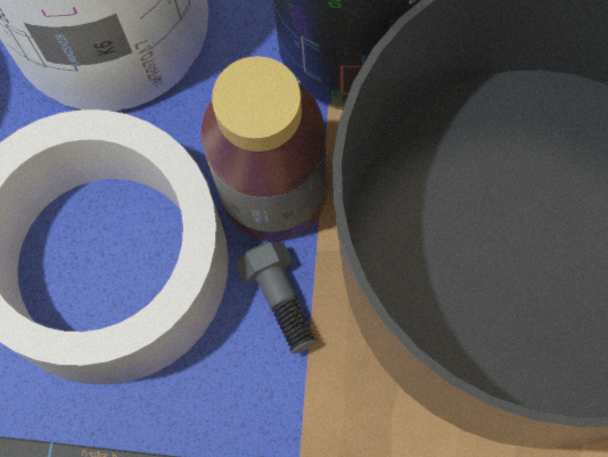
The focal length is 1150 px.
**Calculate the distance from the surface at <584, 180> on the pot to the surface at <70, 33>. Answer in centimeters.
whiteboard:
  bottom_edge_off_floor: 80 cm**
21.8

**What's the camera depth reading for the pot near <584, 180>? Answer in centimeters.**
48.4

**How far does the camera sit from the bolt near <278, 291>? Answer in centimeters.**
46.4

